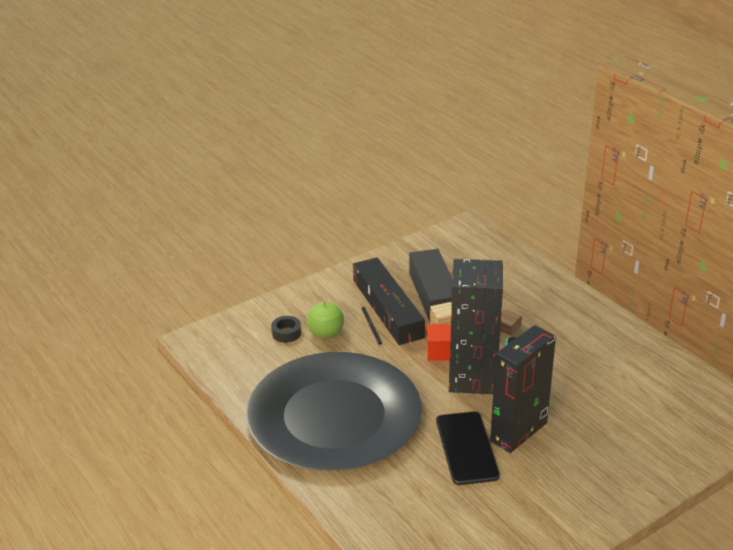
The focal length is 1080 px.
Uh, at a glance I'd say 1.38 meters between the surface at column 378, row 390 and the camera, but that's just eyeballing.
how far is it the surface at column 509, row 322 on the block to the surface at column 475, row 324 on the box Around 0.2 meters.
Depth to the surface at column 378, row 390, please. 1.69 meters.
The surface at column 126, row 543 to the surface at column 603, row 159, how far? 1.59 meters
